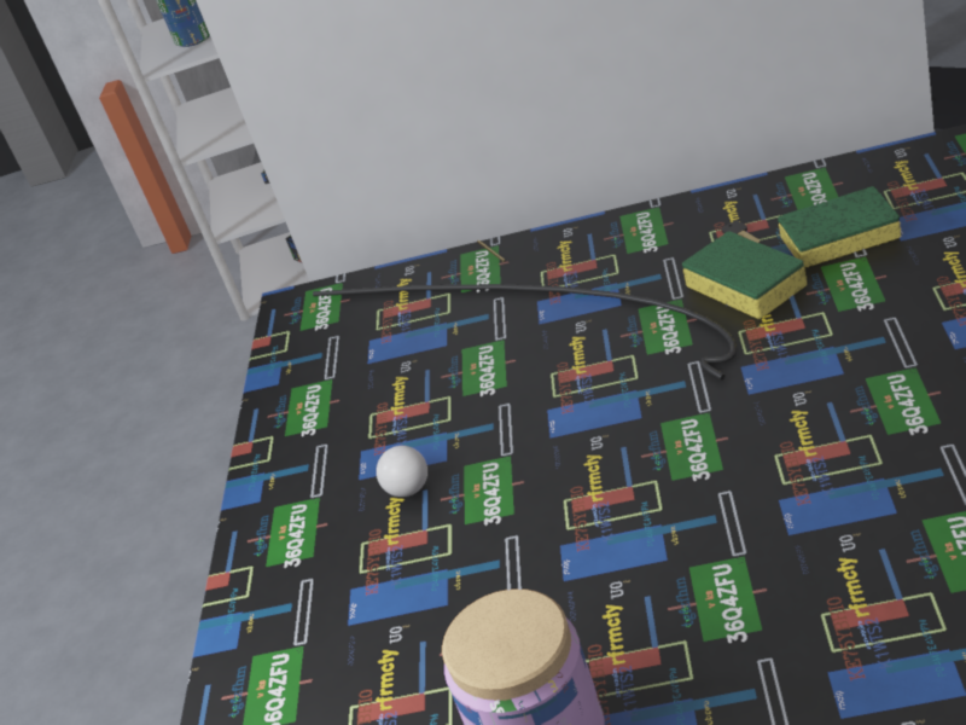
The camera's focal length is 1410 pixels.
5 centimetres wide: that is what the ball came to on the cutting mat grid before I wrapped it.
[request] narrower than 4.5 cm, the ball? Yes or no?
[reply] No.
